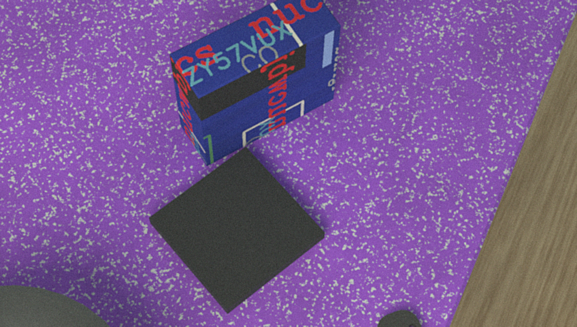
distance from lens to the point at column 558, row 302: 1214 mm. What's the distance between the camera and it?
1214 mm
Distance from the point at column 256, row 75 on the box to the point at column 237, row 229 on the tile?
Around 83 mm
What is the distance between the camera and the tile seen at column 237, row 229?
Around 575 mm
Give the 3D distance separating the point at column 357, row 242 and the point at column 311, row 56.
Around 100 mm
